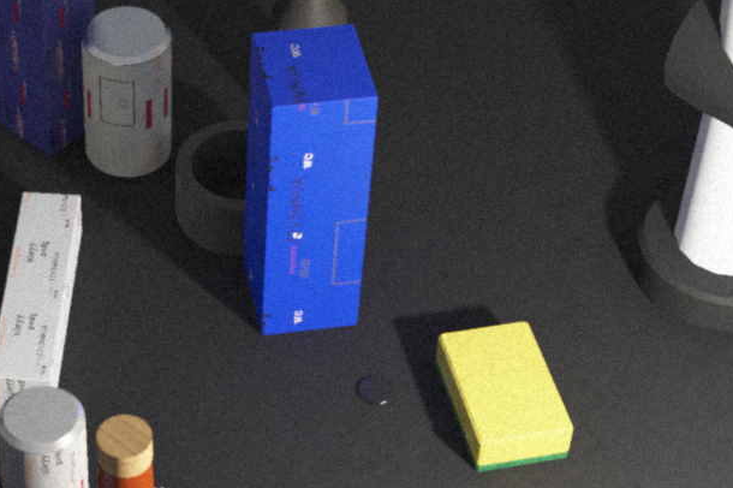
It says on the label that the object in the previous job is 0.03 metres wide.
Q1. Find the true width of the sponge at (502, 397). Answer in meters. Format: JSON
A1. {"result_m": 0.07}

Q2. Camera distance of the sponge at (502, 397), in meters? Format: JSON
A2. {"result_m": 1.41}

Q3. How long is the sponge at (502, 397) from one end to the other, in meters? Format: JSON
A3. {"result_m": 0.1}

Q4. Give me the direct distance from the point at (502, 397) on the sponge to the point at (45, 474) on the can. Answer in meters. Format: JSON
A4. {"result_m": 0.34}

